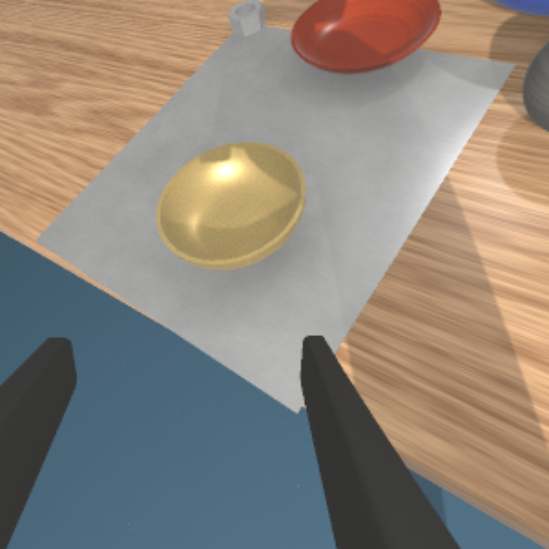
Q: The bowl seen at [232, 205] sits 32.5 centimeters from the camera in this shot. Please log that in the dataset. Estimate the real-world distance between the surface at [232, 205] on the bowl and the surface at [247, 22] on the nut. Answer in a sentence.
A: It comes to 22.4 centimeters.
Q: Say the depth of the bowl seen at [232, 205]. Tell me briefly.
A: Depth: 32.5 centimeters.
